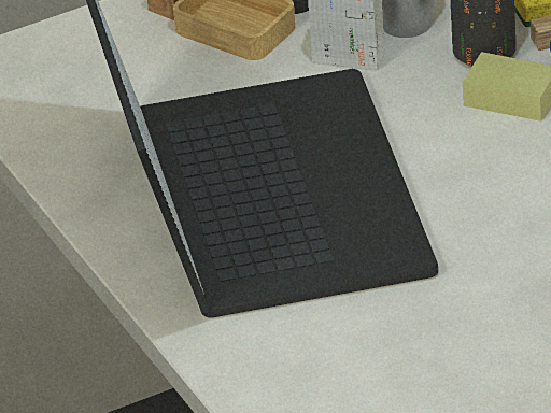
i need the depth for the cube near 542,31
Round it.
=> Around 534 cm.
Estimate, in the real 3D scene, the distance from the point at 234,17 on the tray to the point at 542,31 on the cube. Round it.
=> About 32 cm apart.
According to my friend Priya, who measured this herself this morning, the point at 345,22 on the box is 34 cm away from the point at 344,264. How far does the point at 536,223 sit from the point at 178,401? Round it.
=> It comes to 125 cm.
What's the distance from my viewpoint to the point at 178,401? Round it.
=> The camera is 633 cm from the point at 178,401.
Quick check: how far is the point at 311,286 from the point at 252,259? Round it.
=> 7 cm
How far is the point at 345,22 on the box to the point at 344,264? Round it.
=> It's 34 cm, as stated.
